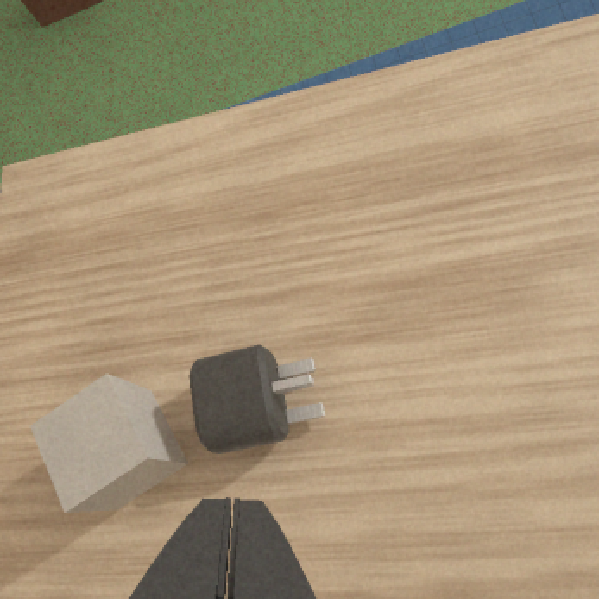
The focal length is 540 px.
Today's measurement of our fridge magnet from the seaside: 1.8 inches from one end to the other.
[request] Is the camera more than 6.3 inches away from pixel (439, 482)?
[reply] Yes
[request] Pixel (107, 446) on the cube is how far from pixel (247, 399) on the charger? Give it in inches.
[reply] Approx. 2.6 inches
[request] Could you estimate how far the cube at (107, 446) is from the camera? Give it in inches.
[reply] Approx. 8.8 inches
